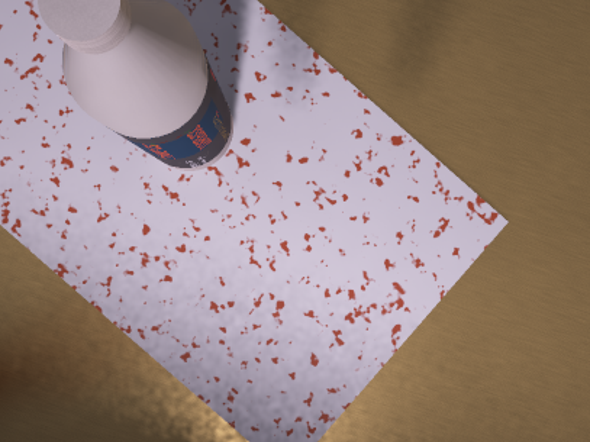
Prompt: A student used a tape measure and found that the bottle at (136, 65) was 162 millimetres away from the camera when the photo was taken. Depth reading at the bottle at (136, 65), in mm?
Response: 162 millimetres

